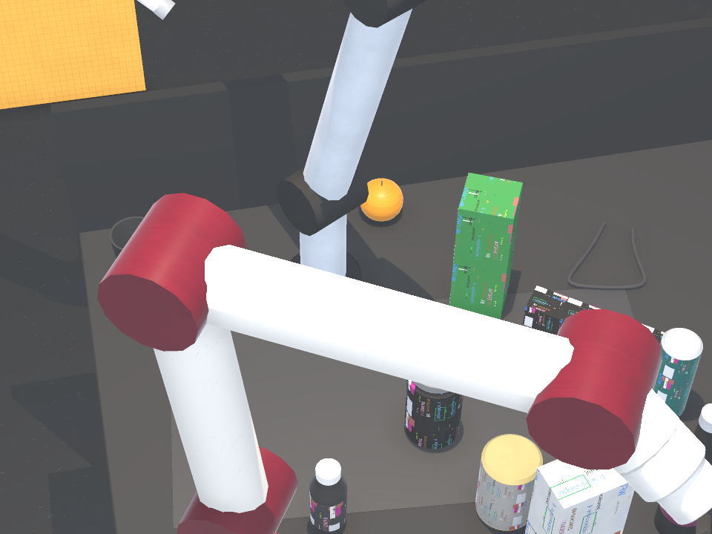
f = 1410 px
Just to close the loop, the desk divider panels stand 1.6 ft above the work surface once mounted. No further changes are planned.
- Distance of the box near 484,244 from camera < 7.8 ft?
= yes
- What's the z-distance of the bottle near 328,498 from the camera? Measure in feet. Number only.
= 5.5
